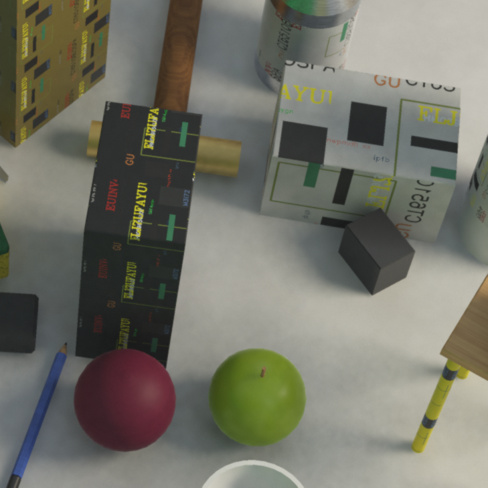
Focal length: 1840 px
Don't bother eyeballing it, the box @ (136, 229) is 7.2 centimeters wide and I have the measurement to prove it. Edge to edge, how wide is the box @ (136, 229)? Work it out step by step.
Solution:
Physical size = 7.2 cm, as given
There's nothing to calculate: the width is 7.2 cm.
